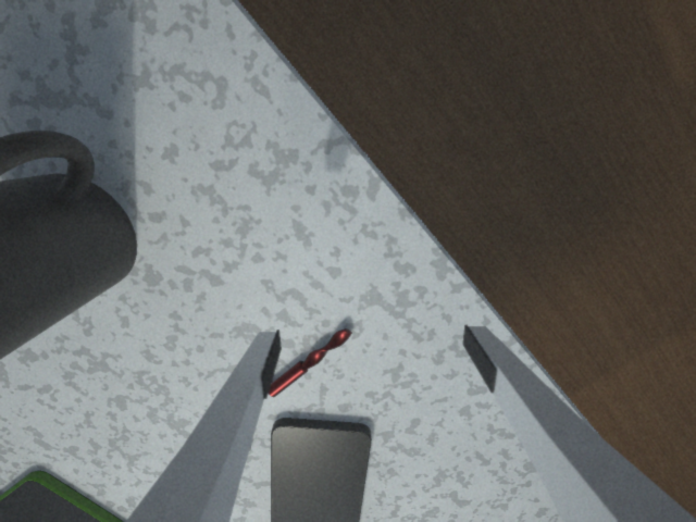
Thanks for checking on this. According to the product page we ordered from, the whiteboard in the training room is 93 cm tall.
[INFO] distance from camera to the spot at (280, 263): 20.2 cm
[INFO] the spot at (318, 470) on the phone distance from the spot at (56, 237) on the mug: 22.4 cm
